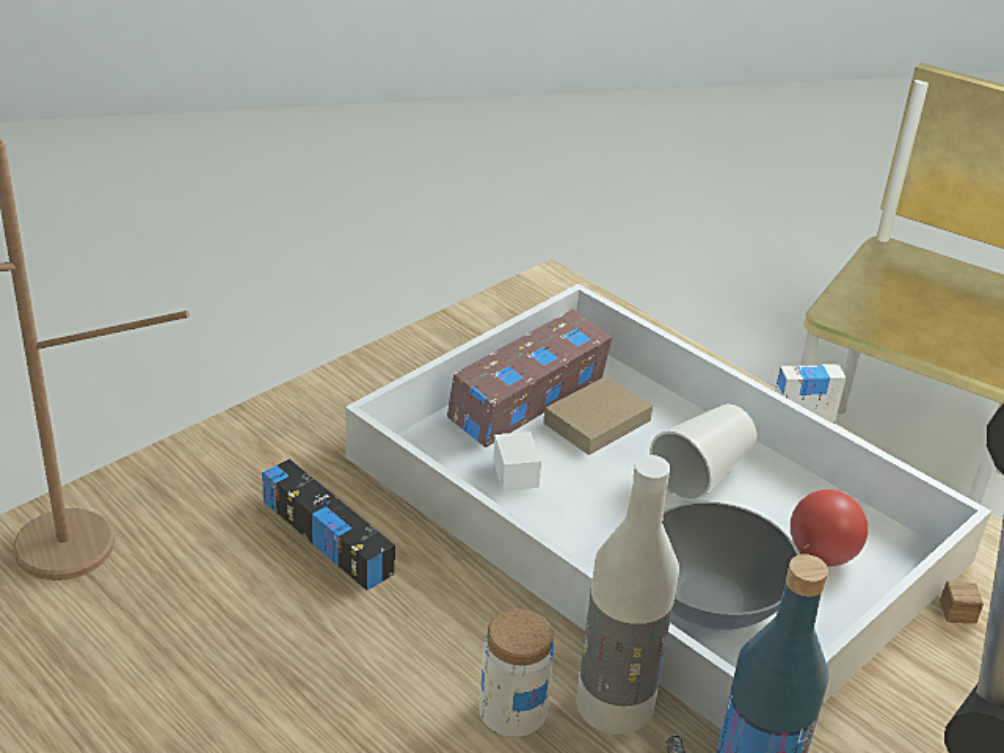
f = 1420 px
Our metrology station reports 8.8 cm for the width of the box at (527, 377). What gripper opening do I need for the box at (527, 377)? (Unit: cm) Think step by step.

Actual size: about 8.8 cm (from the question)
No estimate is needed, so the answer is 8.8 cm.
